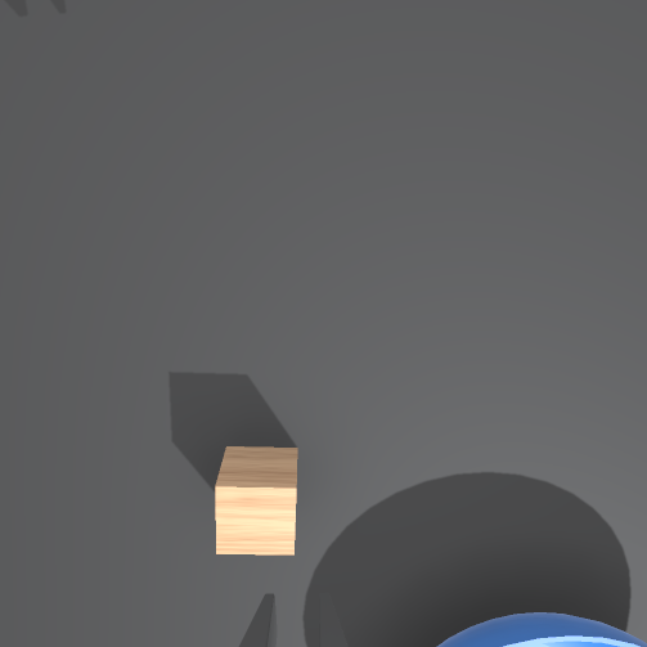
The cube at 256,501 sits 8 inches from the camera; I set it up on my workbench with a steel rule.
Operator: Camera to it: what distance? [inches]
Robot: 8
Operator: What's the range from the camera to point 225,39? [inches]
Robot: 7.4
